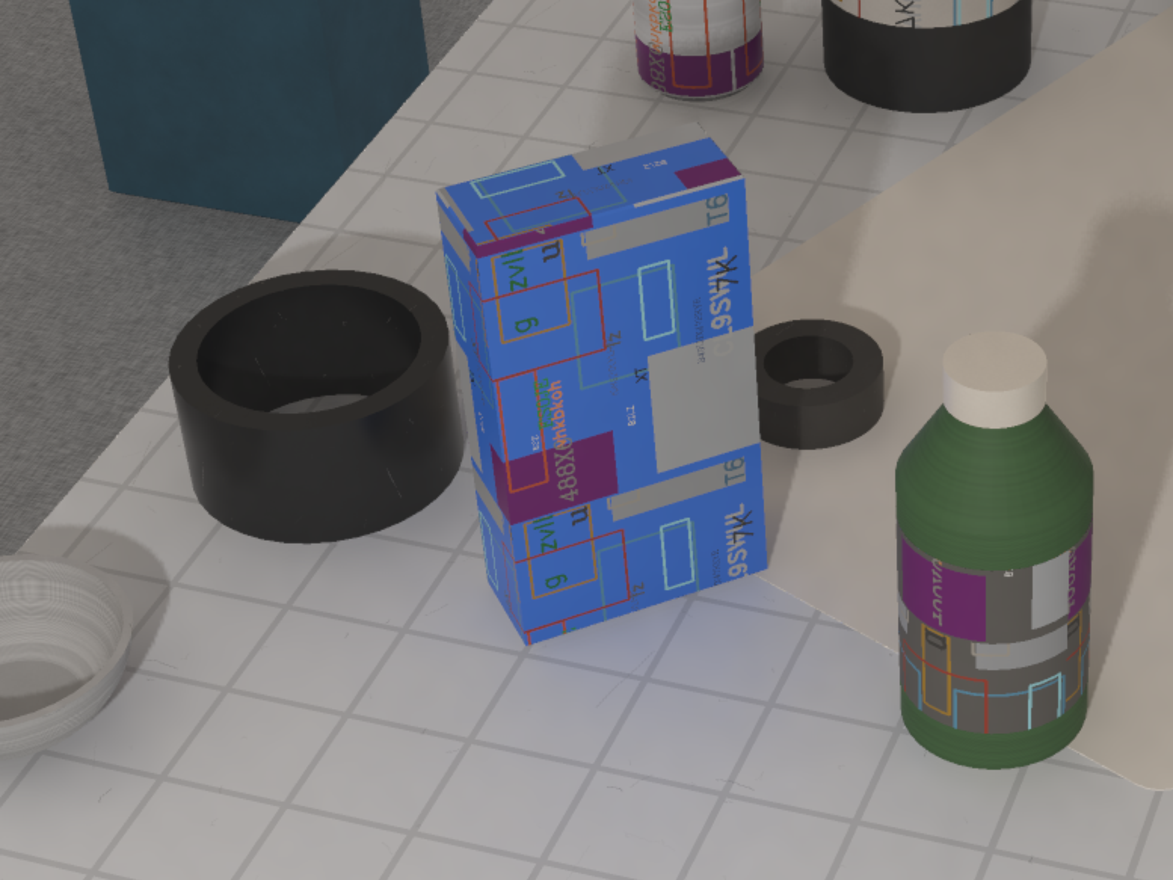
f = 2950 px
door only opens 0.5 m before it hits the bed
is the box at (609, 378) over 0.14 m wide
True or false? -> False
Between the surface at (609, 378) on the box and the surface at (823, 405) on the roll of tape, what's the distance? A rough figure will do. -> 0.13 m
